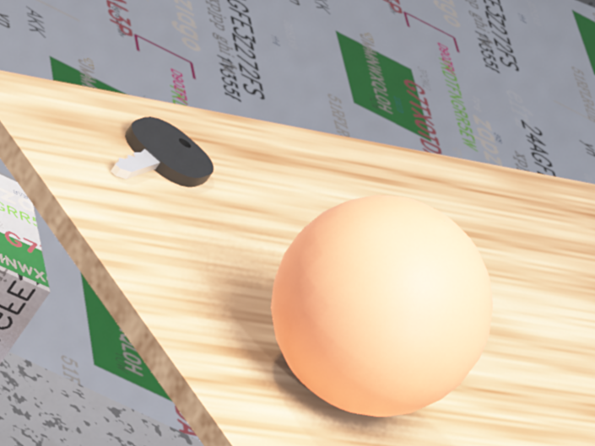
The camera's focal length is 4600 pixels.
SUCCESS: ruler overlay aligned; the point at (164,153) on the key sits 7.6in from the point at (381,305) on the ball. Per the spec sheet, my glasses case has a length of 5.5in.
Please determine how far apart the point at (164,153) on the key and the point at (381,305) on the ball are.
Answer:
7.6in
